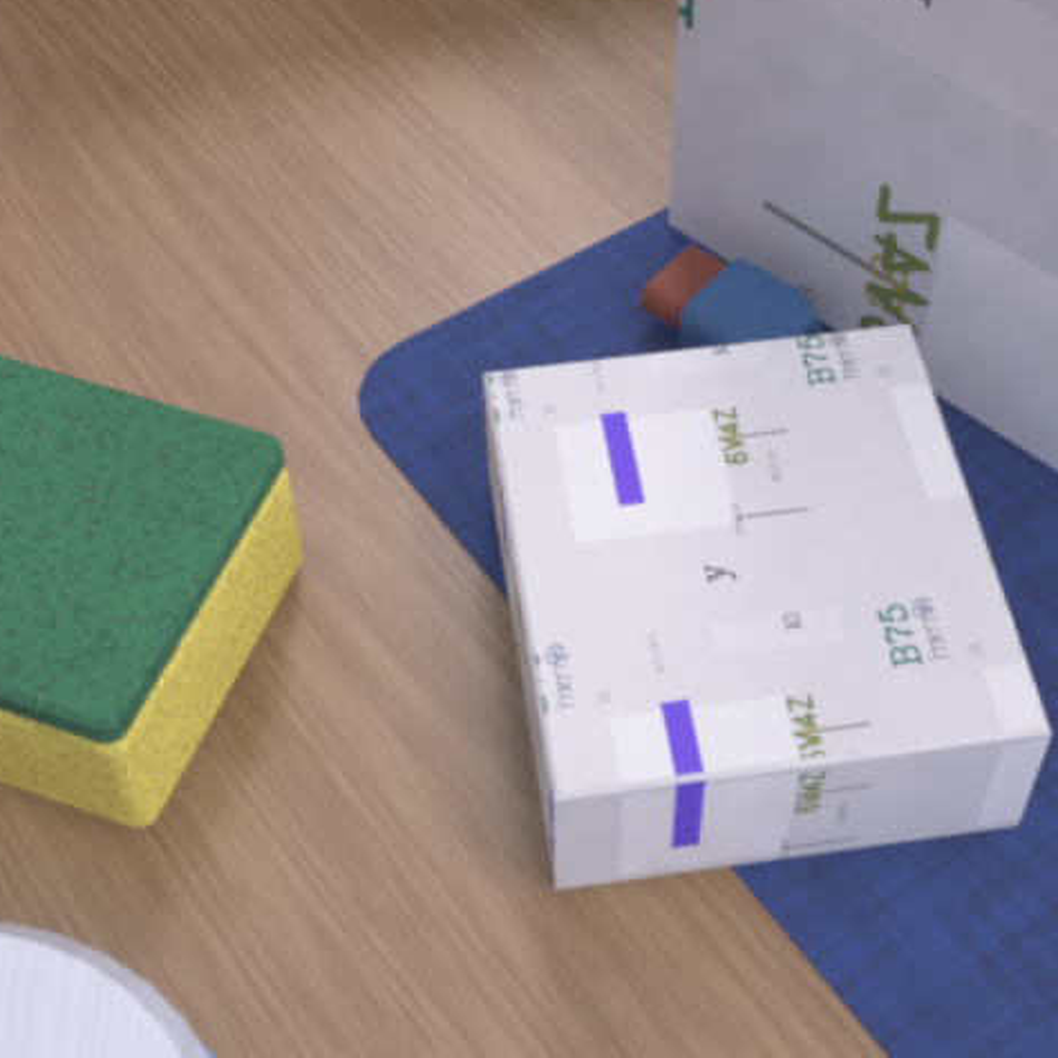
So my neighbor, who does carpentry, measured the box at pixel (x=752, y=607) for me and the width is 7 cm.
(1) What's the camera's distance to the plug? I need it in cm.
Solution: 33.9 cm
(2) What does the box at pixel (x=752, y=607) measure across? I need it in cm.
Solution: 7 cm
